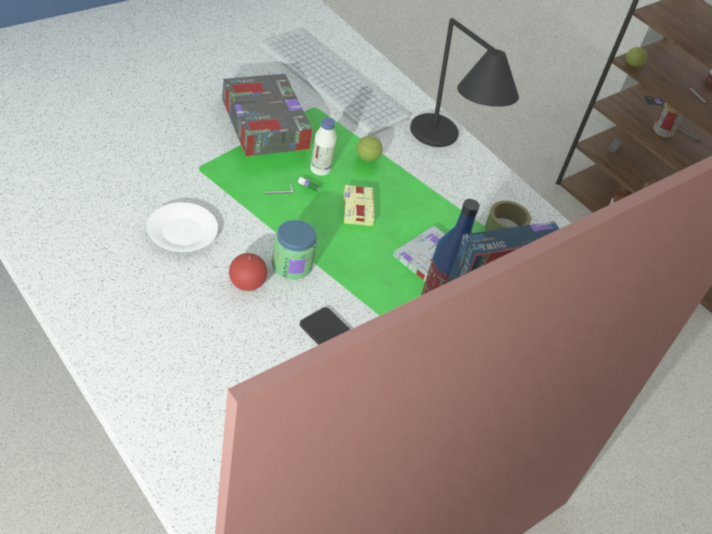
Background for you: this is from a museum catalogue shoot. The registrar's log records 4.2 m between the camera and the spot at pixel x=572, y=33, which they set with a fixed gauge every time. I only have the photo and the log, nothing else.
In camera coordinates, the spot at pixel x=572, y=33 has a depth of 4.2 m.
